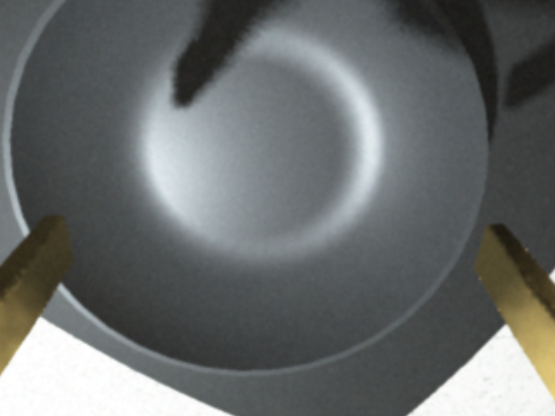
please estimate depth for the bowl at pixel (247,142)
Maybe 16.7 centimetres.
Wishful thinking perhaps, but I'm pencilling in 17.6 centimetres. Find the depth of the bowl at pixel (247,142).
Roughly 16.7 centimetres from the viewpoint.
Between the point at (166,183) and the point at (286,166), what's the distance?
Close to 4.7 centimetres.
